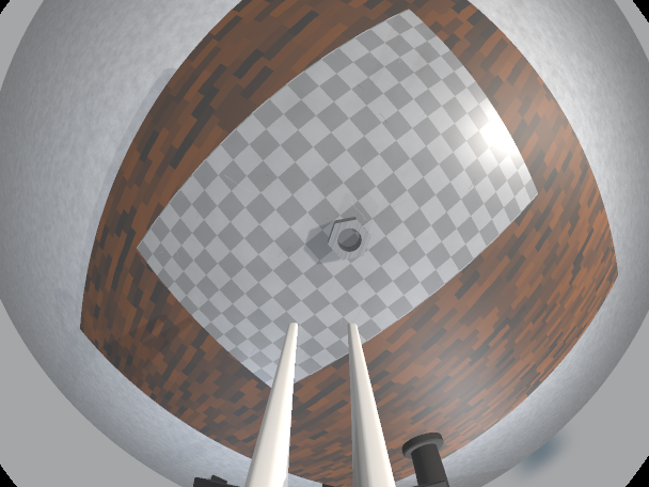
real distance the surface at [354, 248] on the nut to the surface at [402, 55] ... 231 millimeters.
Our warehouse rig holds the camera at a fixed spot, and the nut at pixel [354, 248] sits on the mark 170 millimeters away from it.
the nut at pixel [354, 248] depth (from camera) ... 170 millimeters.
